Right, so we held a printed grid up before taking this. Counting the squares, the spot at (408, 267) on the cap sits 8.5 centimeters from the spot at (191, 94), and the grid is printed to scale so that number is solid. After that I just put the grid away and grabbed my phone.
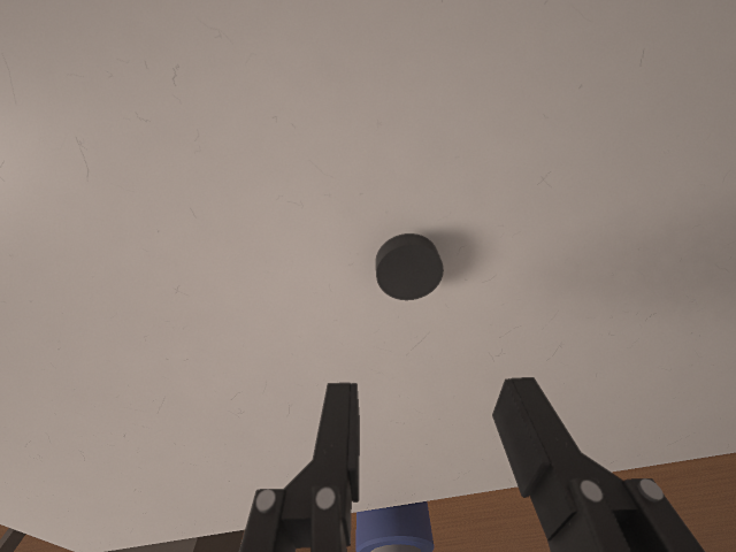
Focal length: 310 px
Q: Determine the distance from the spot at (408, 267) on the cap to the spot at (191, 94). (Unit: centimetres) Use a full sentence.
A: The distance from the spot at (408, 267) on the cap to the spot at (191, 94) is 8.5 centimeters.
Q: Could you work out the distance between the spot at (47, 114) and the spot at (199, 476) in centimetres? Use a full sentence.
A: The segment joining the spot at (47, 114) and the spot at (199, 476) has a length of 22.9 centimeters.
